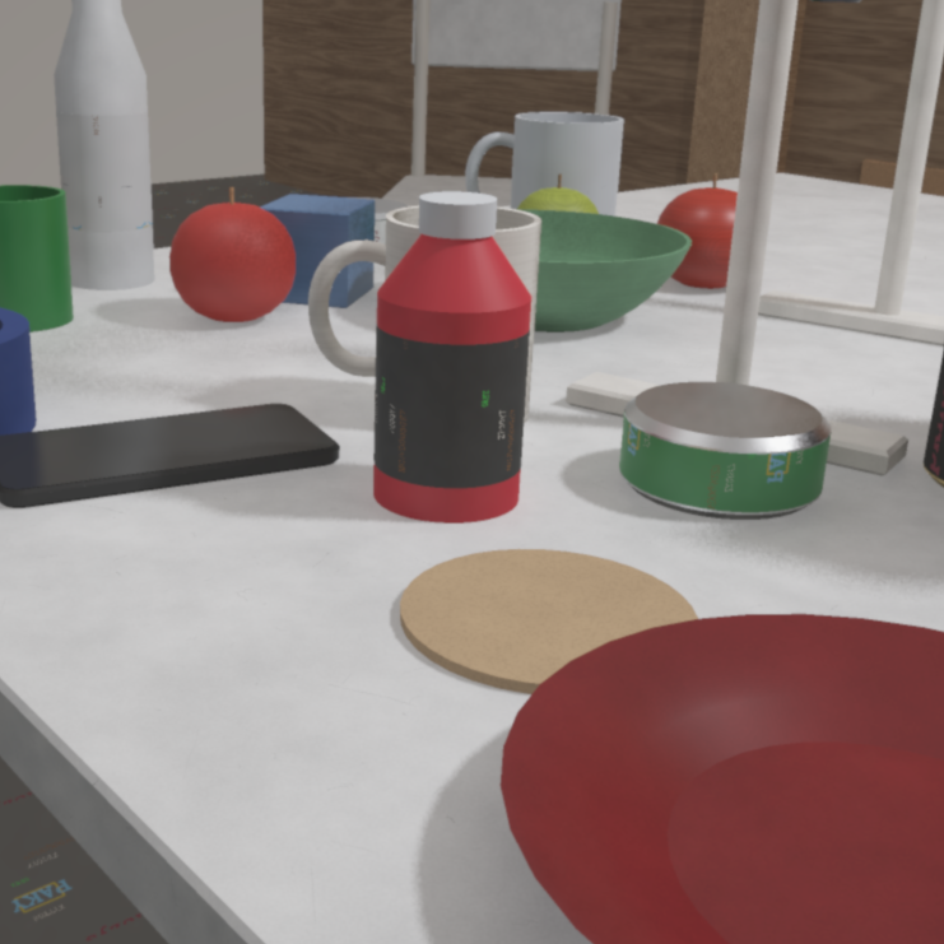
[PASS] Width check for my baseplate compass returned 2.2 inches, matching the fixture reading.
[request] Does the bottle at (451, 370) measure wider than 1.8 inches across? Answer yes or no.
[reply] yes
